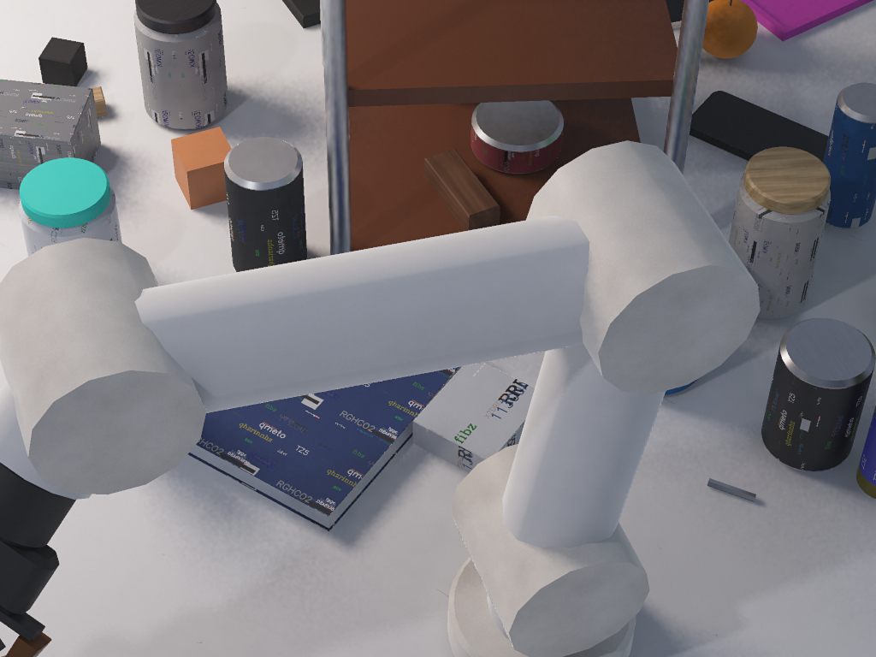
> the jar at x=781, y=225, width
Probably around 0.07 m.
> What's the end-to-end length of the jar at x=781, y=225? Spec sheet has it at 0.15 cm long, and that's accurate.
0.15 cm can't be right. It looks like about 0.15 m.
